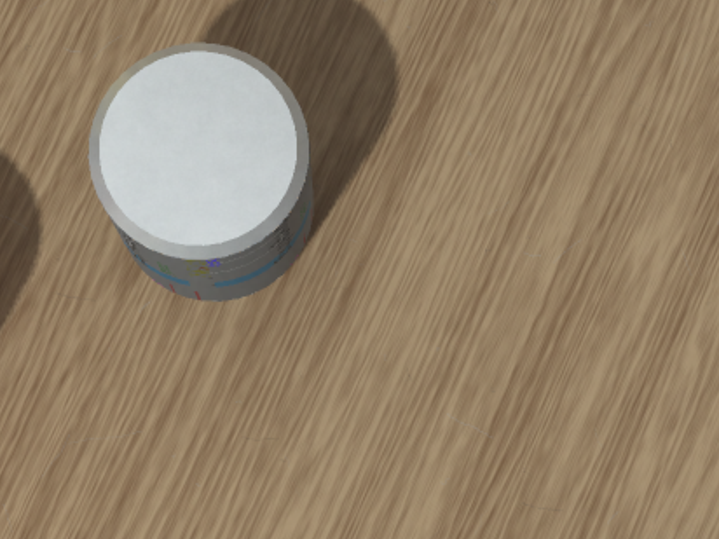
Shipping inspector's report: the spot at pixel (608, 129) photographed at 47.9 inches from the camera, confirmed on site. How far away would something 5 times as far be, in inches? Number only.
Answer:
239.5
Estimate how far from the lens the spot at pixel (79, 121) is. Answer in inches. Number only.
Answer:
47.9
